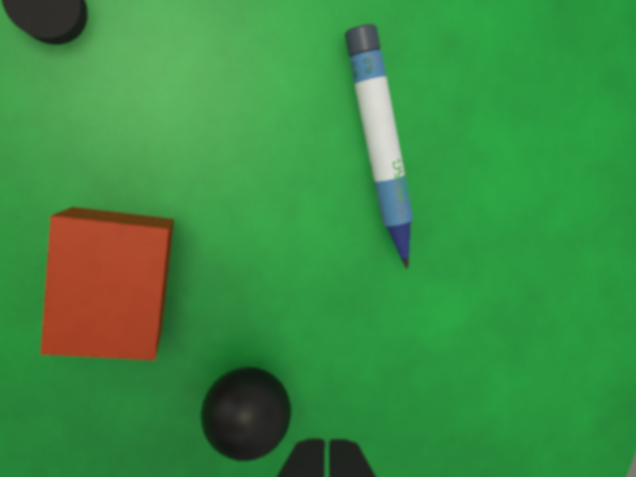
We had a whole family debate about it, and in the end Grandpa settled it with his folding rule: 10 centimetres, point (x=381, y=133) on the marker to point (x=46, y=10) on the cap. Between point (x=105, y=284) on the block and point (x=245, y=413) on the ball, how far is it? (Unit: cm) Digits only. 5.5
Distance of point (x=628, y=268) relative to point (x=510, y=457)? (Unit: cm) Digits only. 9.1
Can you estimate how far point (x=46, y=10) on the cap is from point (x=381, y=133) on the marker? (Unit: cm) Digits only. 10
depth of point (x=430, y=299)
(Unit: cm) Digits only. 18.7
